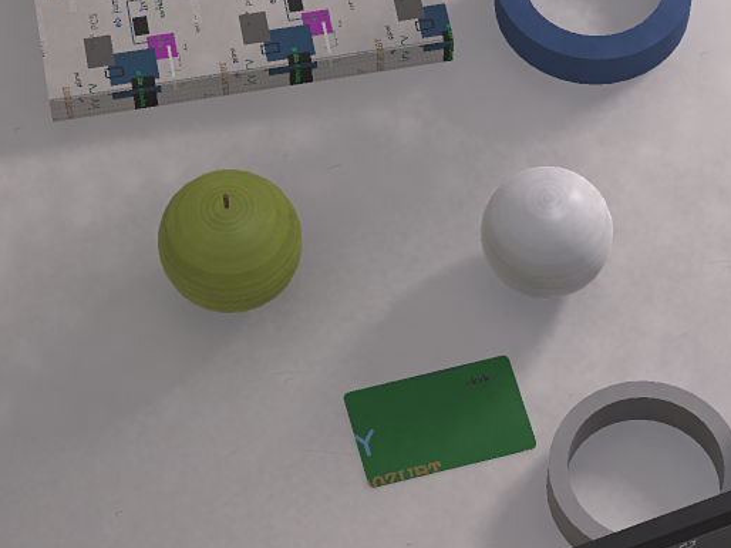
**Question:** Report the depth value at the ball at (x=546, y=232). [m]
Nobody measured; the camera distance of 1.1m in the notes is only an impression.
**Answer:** About 1.44m

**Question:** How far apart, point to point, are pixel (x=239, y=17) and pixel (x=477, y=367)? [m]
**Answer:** About 0.24m

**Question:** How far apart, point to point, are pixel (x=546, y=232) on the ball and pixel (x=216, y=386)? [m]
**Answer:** About 0.18m

